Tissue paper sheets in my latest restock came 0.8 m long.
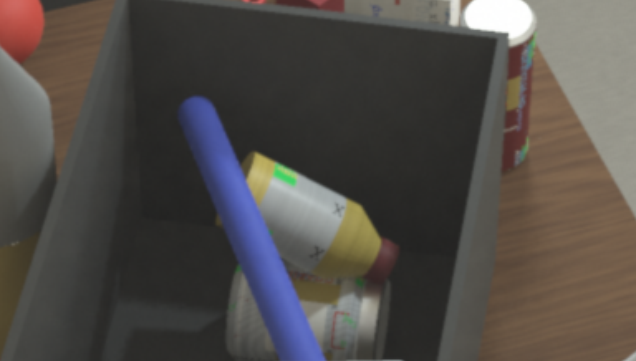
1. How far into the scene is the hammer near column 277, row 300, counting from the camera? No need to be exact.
1.8 m
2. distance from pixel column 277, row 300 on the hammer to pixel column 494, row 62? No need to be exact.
0.2 m
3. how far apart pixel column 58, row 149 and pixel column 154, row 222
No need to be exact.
0.1 m
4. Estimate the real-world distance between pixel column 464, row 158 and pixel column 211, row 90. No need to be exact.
0.2 m
